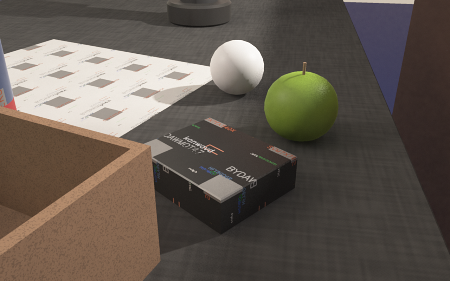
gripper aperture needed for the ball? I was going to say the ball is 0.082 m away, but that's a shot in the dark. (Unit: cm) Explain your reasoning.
Distance ≈ 45.6 cm
Endpoints: (214, 53), (259, 81)
Apparent span = √((259 − 214)² + (81 − 53)²) = 53 px
Focal length ≈ 450 px
Real span = distance × apparent span ÷ focal length = 45.6 × 53 ÷ 450 = 5.4 cm
